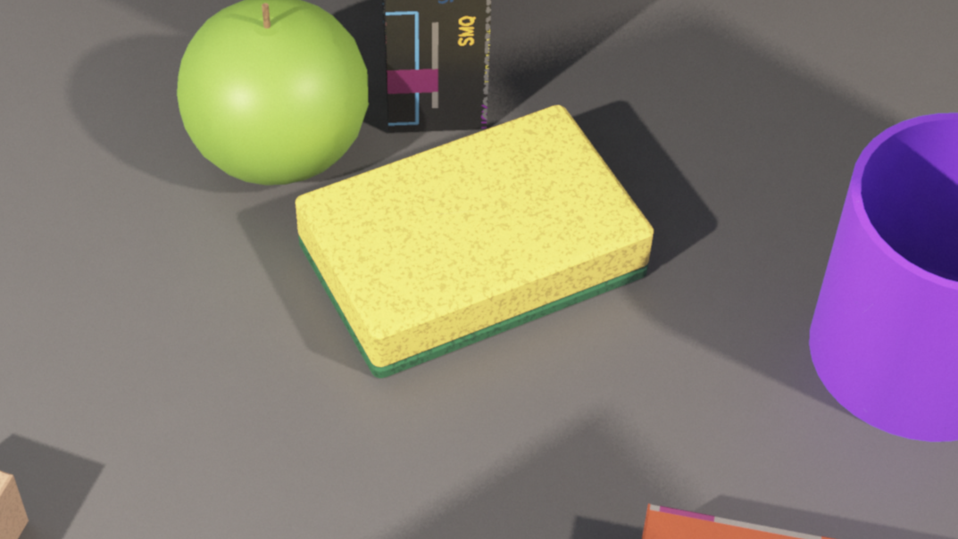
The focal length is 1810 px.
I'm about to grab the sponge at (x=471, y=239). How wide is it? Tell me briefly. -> About 7.4 cm.
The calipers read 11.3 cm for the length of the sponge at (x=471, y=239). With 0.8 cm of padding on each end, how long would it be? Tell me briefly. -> That would be 12.9 cm.
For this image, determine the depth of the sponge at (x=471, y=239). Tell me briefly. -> 64.2 cm from the camera.
